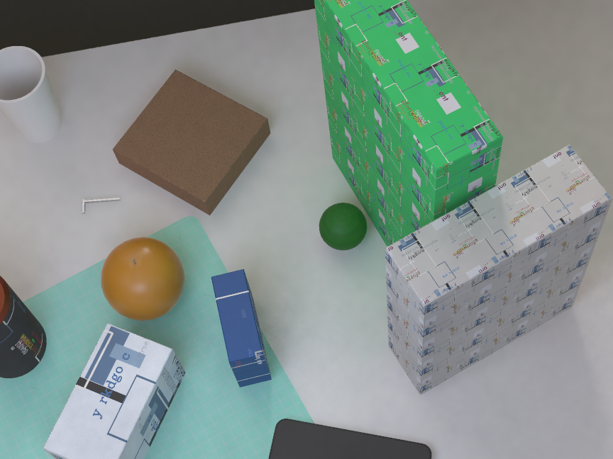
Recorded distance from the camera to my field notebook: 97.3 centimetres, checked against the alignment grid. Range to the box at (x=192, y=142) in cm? I'd estimate 116 centimetres.
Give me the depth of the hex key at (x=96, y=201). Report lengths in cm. It's about 117.3 centimetres away.
